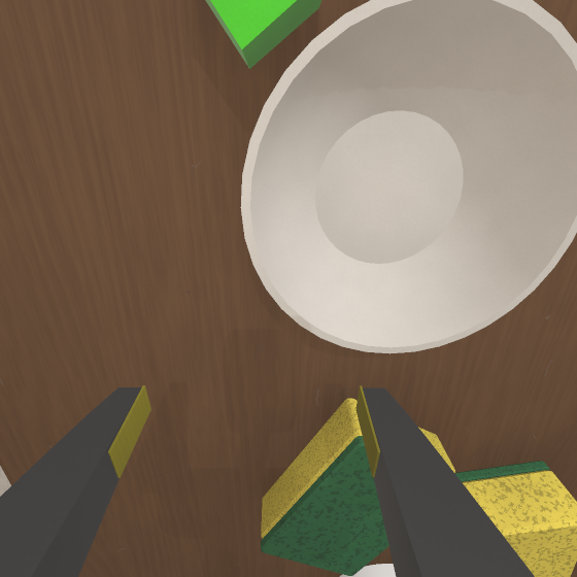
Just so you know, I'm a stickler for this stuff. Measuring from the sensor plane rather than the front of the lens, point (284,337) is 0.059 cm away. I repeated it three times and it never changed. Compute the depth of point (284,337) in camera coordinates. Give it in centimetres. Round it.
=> Roughly 17 cm. The 0.059 cm figure must have the wrong number or unit.
